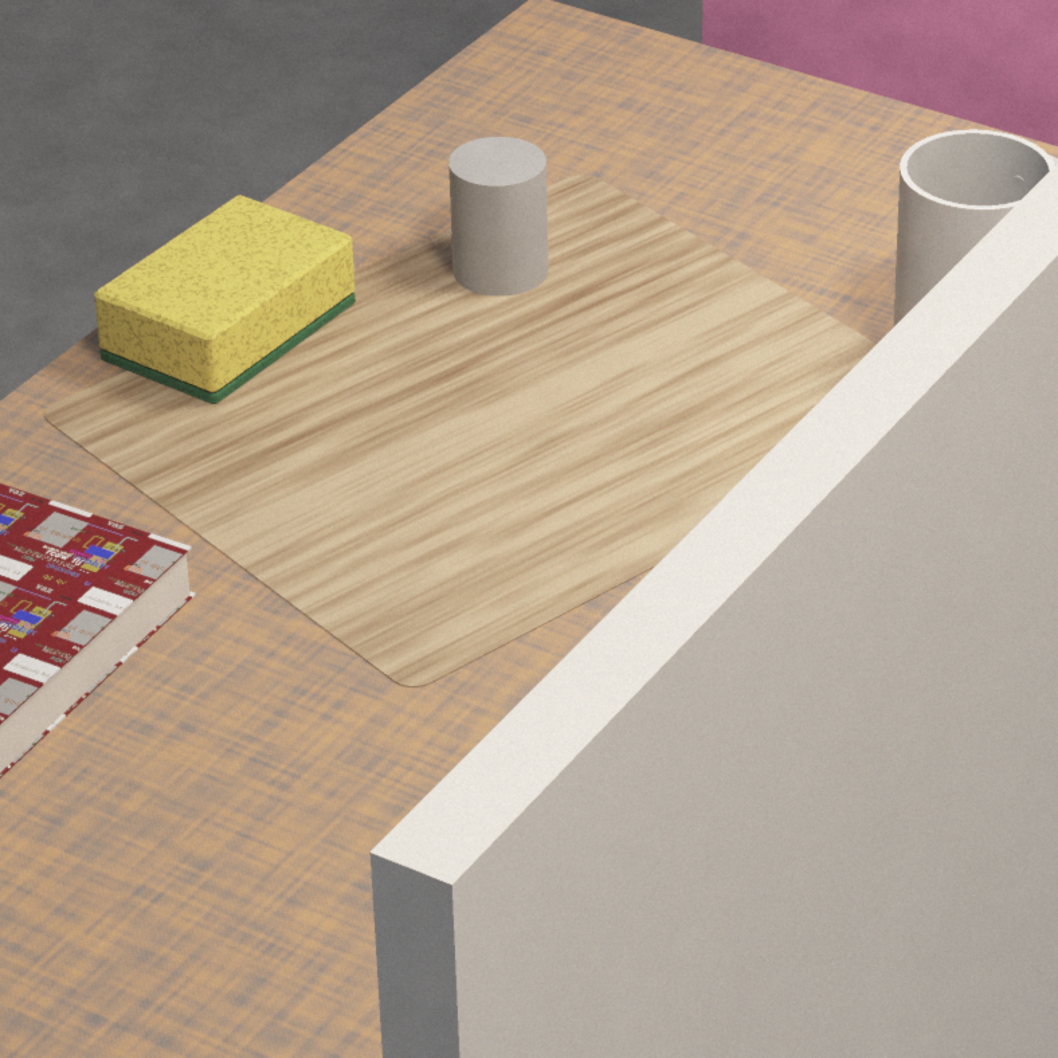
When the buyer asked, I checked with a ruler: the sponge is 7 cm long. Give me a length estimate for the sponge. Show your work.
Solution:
Actual size = 7.0 cm (your figure)
Answer: 7.0 cm
